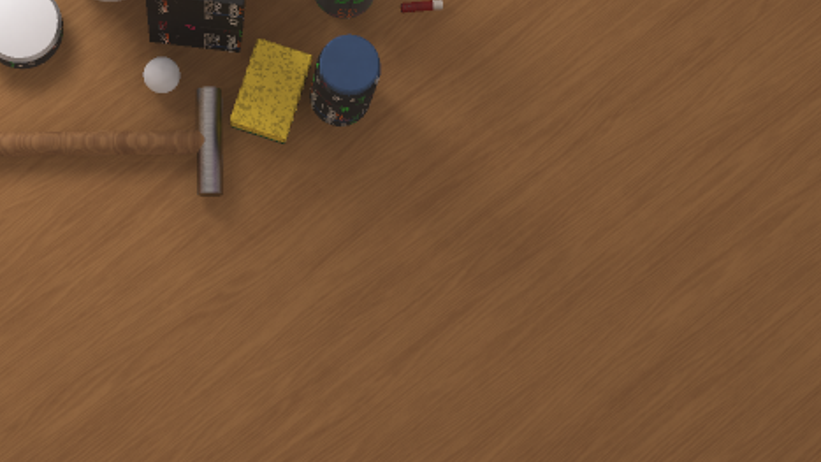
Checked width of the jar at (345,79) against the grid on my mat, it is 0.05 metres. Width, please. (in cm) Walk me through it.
Real size = 5.0 cm (as stated)
No estimate is needed, so the answer is 5.0 cm.
